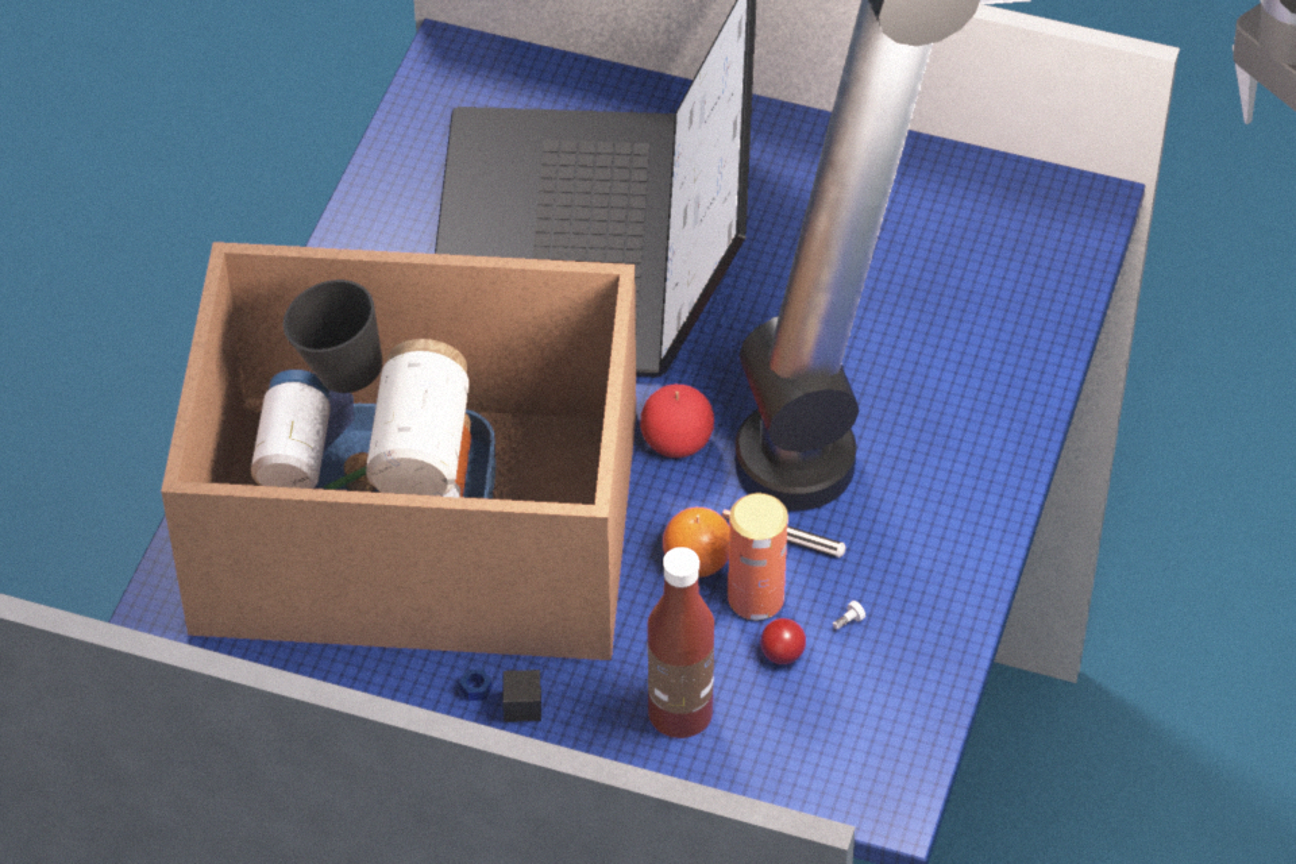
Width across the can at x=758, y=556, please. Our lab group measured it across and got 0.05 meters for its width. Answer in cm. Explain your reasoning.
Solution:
Physical span ≈ 5.0 cm, as given
No estimate is needed, so the answer is 5.0 cm.
